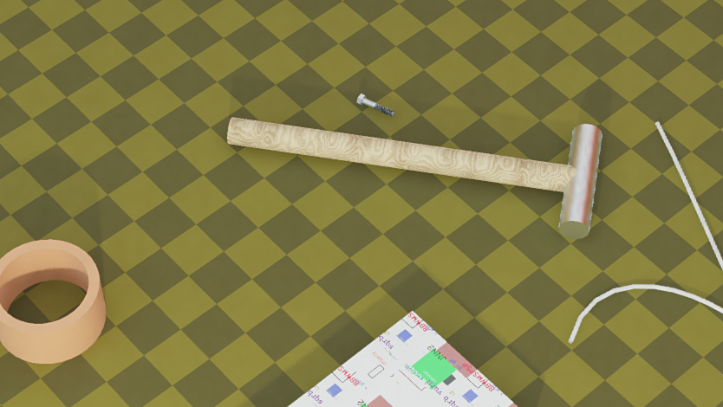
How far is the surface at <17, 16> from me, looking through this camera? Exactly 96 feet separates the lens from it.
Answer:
96 feet can't be right. It looks like about 5.8 feet.
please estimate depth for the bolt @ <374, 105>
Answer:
about 5.5 feet
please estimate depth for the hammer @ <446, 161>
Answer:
about 5.3 feet
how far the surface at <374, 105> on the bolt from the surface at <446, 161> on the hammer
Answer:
about 0.3 feet
